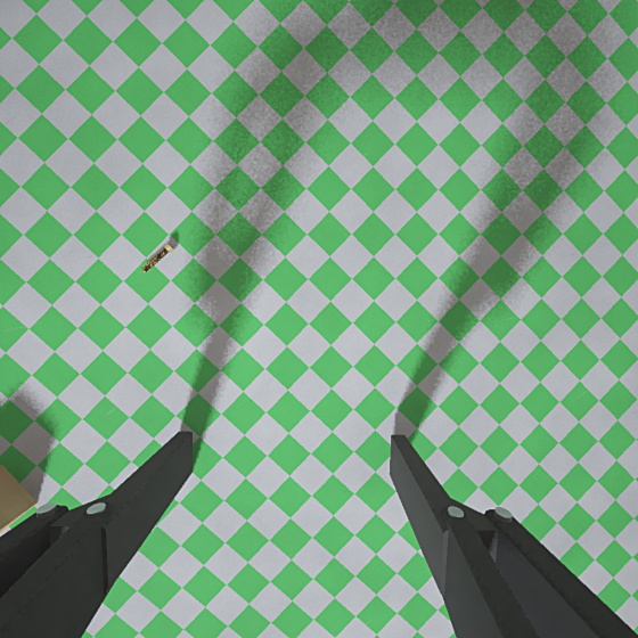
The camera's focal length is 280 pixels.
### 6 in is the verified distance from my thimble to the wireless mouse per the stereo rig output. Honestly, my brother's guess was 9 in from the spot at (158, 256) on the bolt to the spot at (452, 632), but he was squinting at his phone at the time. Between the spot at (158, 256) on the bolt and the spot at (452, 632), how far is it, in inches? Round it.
10

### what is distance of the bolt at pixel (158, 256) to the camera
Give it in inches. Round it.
5

